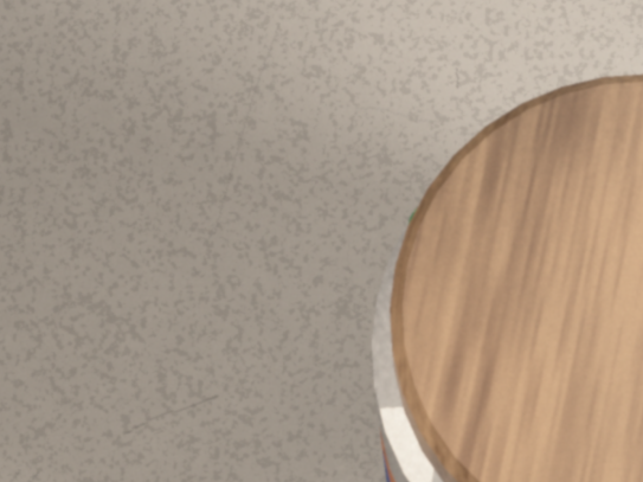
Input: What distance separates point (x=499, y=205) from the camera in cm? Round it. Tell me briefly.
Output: In camera coordinates, point (x=499, y=205) has a depth of 71 cm.
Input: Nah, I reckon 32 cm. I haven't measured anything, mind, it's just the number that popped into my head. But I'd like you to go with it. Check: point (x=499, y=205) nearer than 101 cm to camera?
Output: Yes.
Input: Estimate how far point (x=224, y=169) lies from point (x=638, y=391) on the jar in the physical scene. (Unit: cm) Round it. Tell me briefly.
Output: Measured in 3D, the distance from point (x=638, y=391) on the jar to point (x=224, y=169) is 15 cm.
